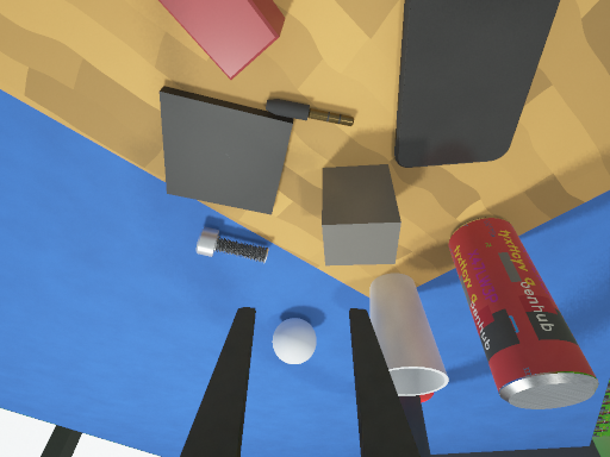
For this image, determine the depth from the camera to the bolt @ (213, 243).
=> 288 mm
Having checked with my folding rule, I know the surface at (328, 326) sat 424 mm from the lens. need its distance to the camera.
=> 424 mm
